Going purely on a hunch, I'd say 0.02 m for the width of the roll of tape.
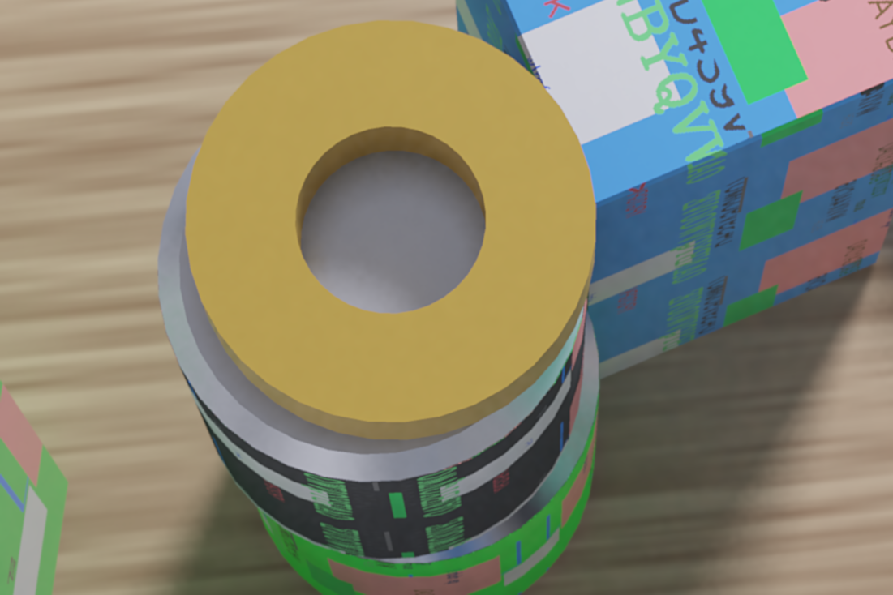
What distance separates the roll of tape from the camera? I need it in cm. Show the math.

Physical size: about 6.8 cm
Endpoints: (186, 229), (594, 229)
Size in the image = 594 - 186 = 408 px
Focal length: about 4810 px
Distance = focal length * physical size / size in the image = 4810 * 6.8 / 408 = 80.2 cm
